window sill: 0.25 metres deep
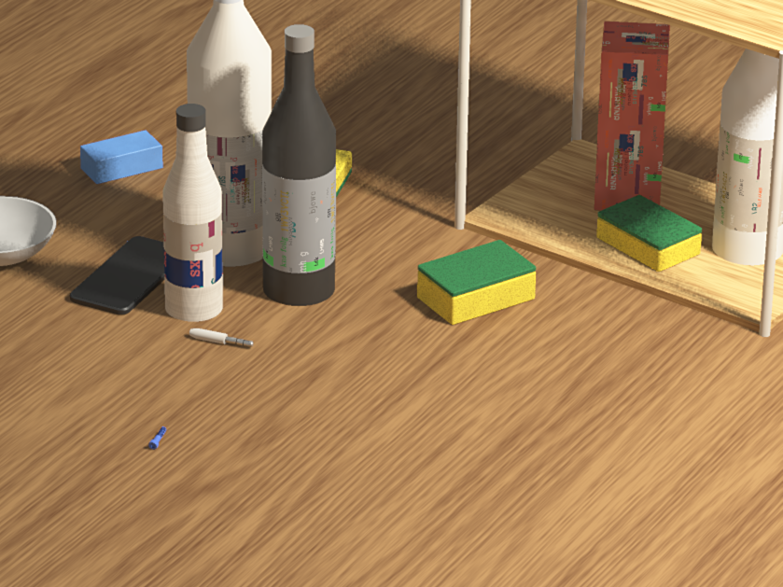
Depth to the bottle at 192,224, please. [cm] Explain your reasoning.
Real size: about 5.9 cm
Opposite edges: (163, 213), (221, 212)
Size in pixels = sqrt((221 - 163)^2 + (213 - 212)^2) = 58 px
Focal length: about 3770 px
Depth = focal length * real size / size in pixels = 3770 * 5.9 / 58 = 383.5 cm
